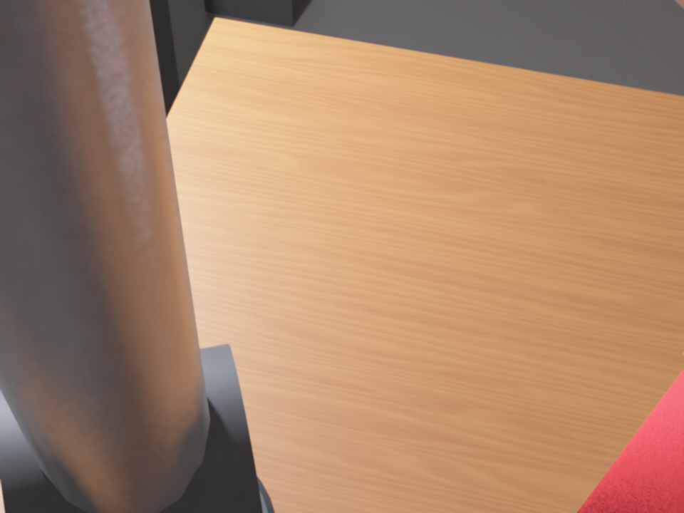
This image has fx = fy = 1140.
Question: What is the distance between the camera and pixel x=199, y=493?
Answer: ~49.2 cm

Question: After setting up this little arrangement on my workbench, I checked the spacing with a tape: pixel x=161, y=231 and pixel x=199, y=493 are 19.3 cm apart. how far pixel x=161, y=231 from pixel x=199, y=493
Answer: 19.3 cm

